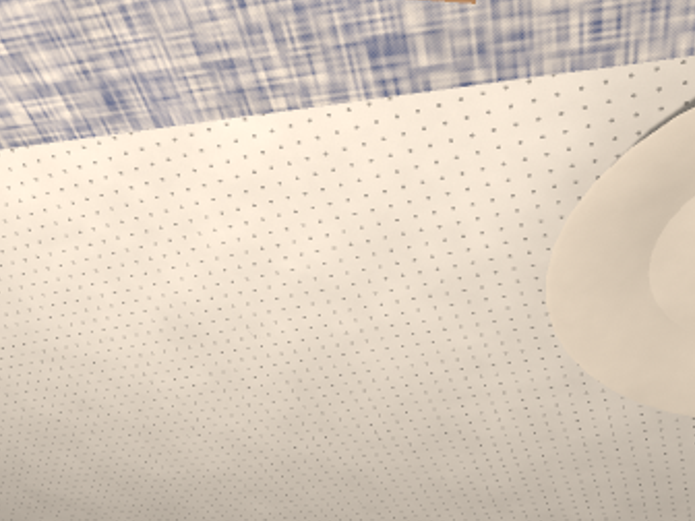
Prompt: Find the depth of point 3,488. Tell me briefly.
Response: Approximately 75.4cm.

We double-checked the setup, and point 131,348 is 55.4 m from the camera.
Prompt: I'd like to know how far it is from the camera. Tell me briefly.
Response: About 55.4cm, going by the photo. Is 55.4 m a typo?

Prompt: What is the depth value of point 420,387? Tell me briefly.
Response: It's roughly 54.3cm from the lens.

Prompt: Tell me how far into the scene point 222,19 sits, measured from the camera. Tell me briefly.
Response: 36cm or so.

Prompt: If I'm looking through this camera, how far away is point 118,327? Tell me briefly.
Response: Its depth is about 53.8cm.

